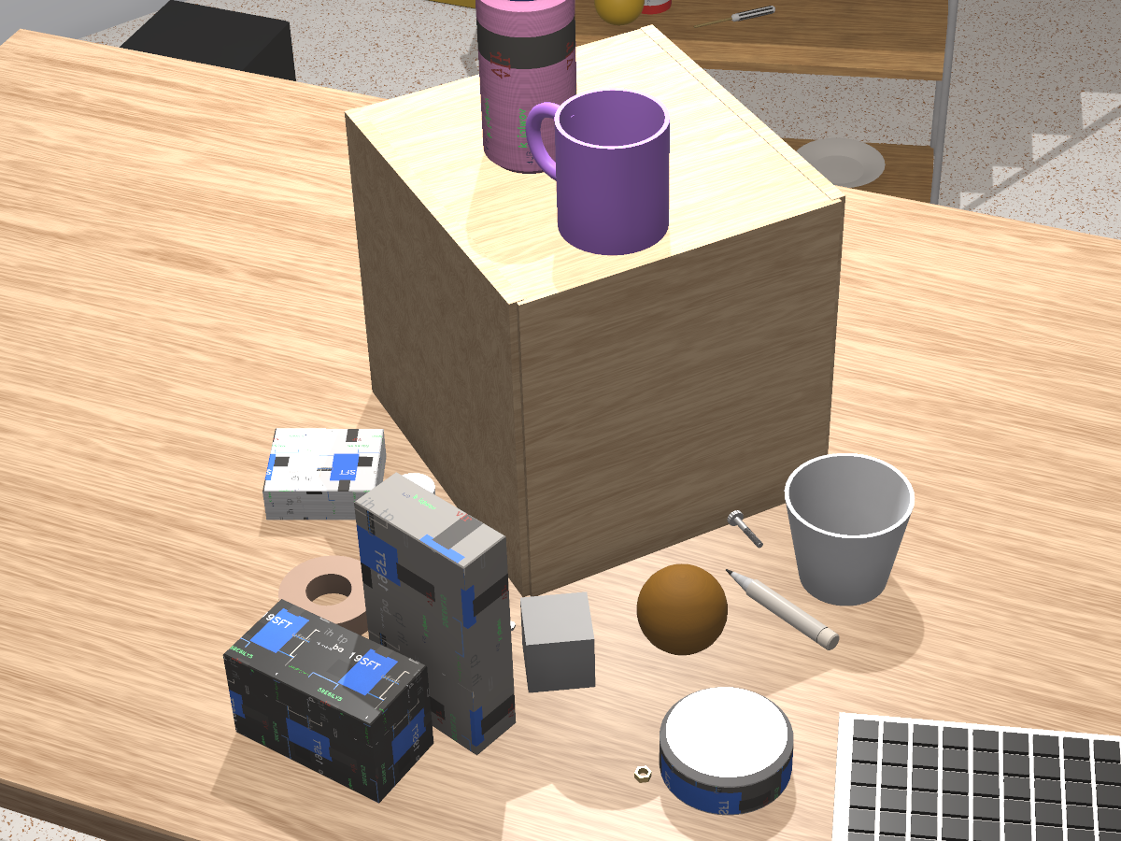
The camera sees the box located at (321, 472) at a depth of 5.3 ft.
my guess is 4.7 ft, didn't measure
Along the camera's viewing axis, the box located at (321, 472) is 5.3 ft out.
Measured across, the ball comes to 0.2 ft.
